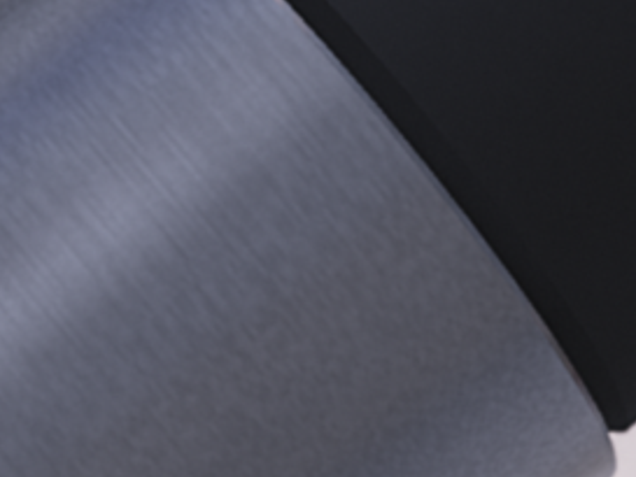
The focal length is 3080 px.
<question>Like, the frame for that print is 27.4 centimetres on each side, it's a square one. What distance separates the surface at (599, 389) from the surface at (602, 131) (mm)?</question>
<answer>A straight line from the surface at (599, 389) to the surface at (602, 131) would be 27 mm long.</answer>
